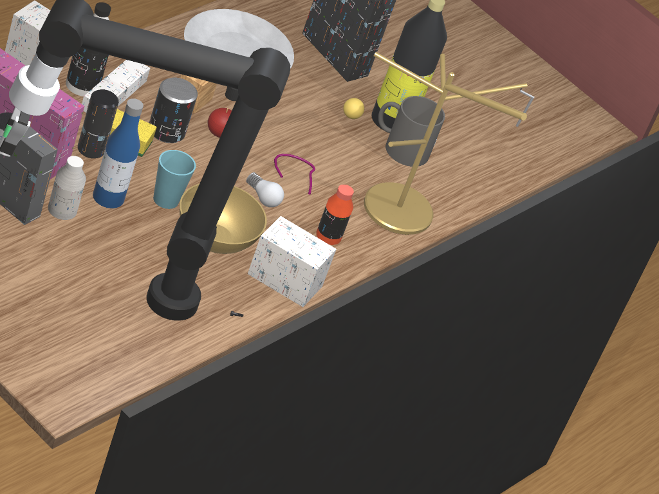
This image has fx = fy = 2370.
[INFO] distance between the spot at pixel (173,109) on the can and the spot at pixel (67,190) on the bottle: 0.33 m.
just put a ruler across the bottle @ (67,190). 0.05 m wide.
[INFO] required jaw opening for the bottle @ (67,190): 0.05 m.
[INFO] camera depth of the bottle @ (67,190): 4.11 m.
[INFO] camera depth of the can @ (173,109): 4.33 m.
